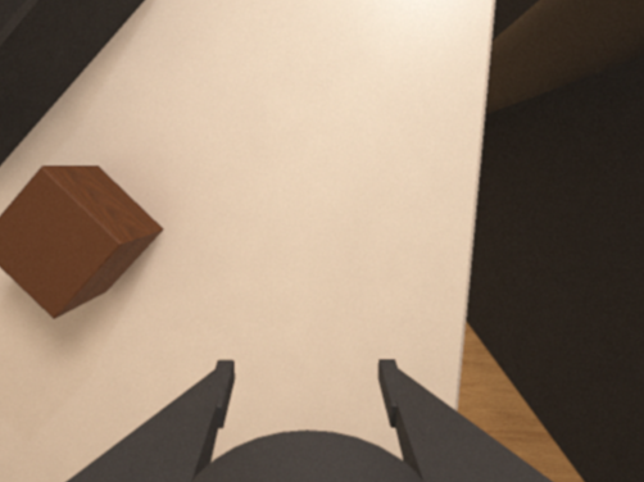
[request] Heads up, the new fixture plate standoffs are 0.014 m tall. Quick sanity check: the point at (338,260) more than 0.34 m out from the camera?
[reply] nope
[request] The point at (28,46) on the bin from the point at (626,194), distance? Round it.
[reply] 0.56 m
